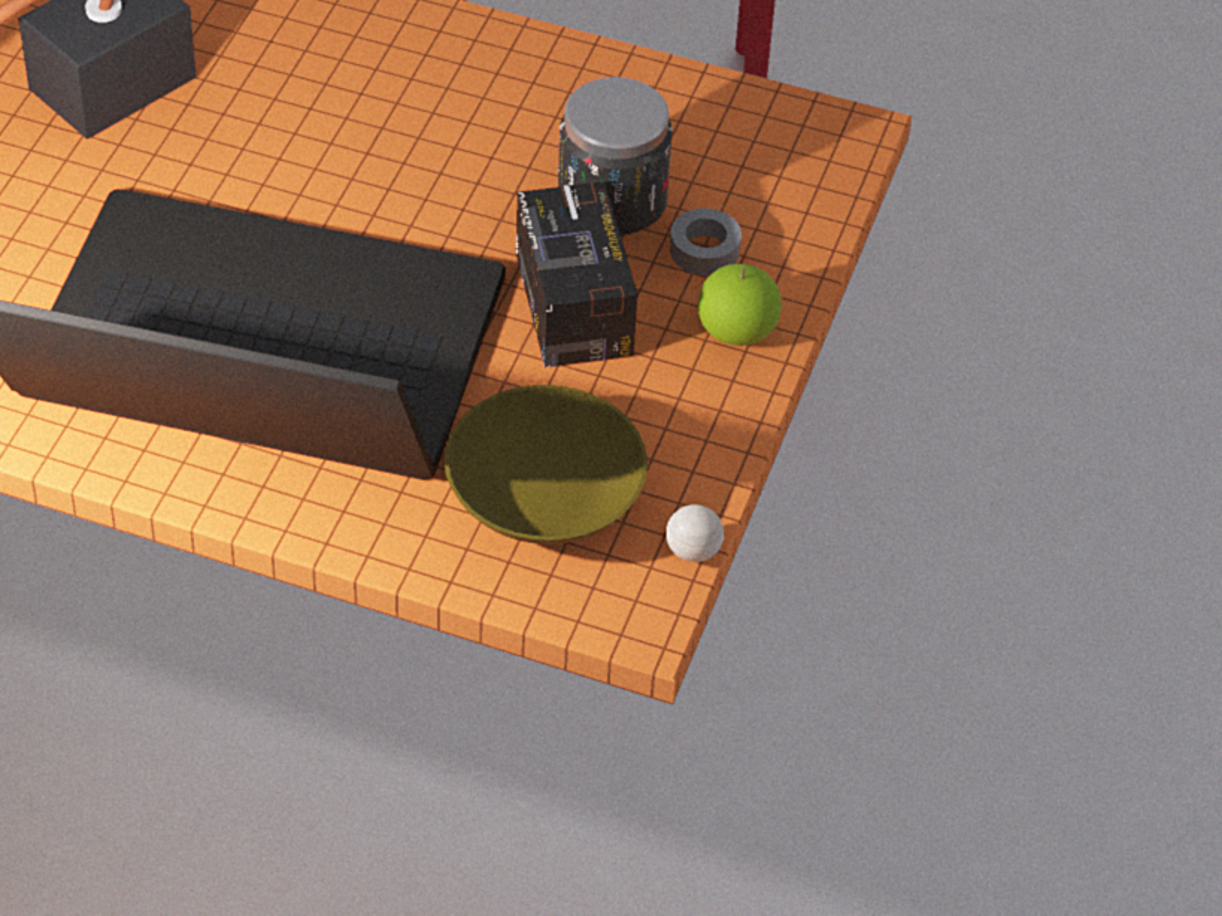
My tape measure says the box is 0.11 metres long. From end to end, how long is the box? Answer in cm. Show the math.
Physical size ≈ 11.0 cm (your figure)
No estimate is needed, so the answer is 11.0 cm.
